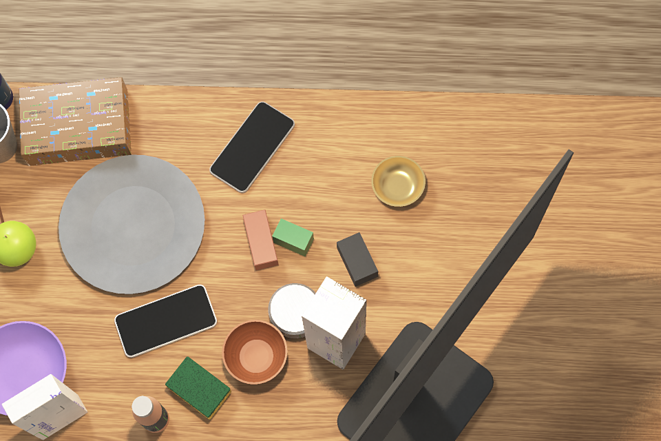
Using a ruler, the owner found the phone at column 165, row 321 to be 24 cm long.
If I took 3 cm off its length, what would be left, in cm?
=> 21
